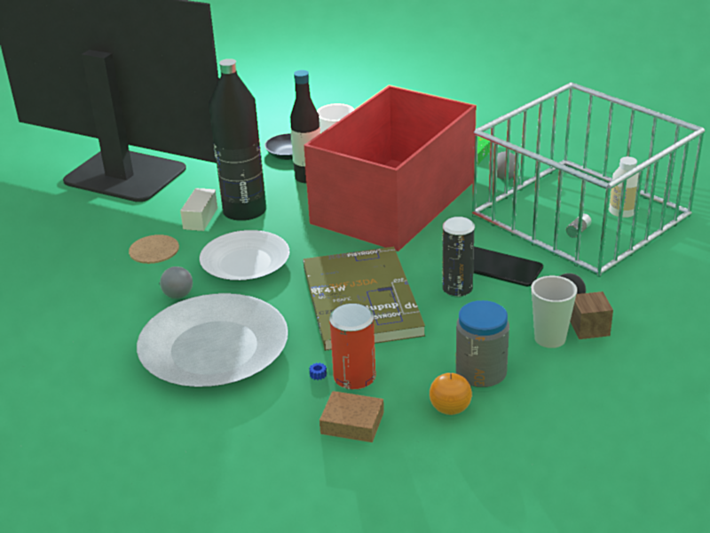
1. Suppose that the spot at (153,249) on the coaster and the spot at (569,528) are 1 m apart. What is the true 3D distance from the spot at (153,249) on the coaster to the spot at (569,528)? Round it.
1 m
